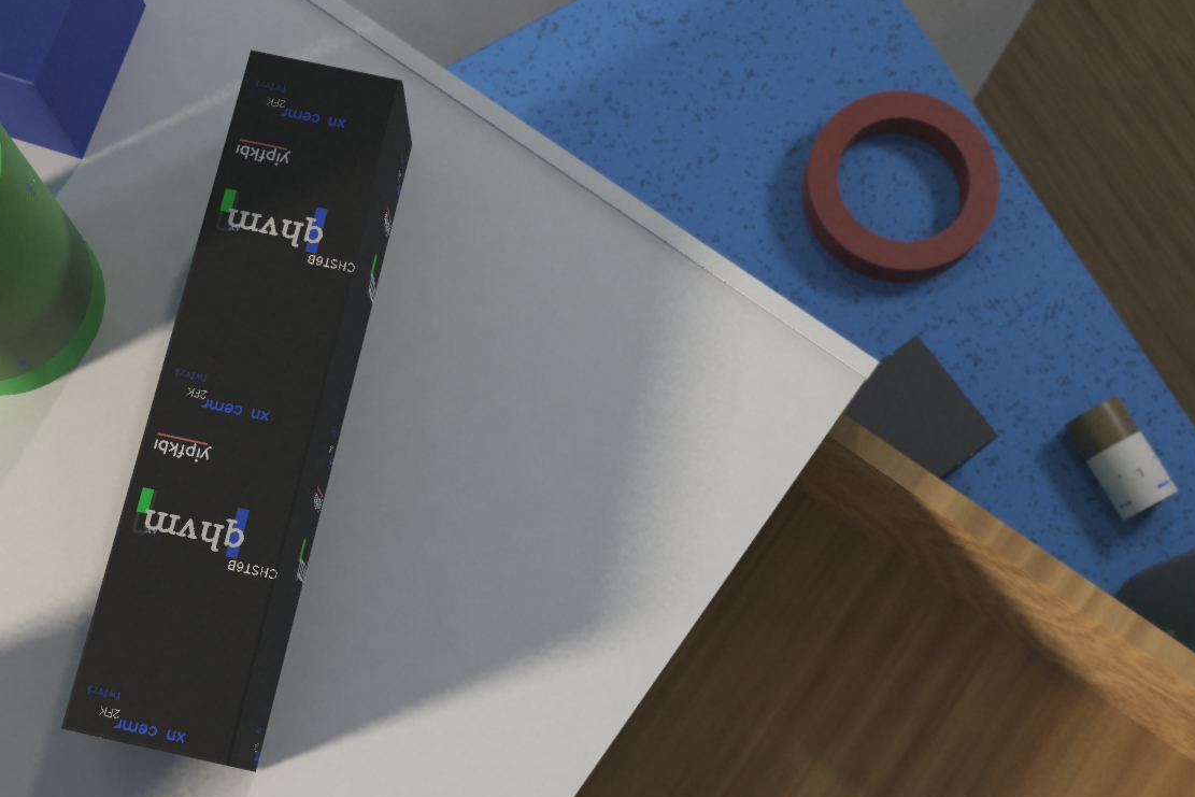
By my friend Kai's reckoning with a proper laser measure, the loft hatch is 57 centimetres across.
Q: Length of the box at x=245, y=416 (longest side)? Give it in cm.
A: 17.8
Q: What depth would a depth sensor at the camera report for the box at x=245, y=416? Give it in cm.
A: 42.2
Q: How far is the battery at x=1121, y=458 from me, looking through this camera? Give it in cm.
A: 92.7
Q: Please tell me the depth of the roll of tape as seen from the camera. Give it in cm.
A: 99.1
